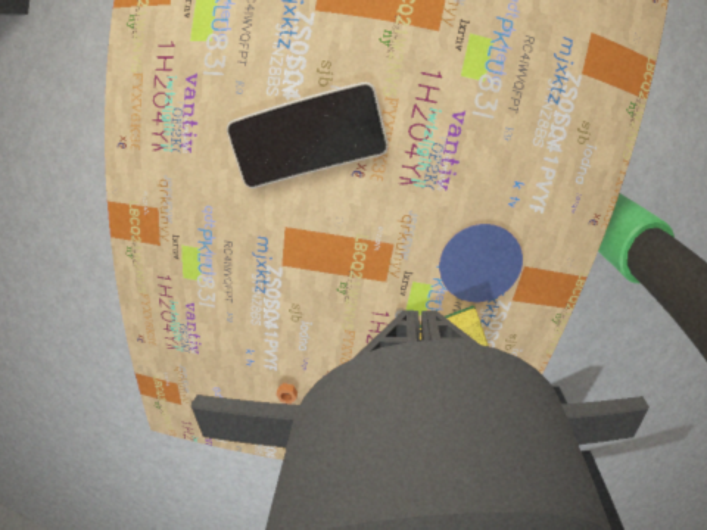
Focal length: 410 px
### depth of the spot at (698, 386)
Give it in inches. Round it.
65

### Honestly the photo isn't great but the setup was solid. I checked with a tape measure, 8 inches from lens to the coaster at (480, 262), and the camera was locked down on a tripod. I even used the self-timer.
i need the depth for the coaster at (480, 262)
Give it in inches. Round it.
8

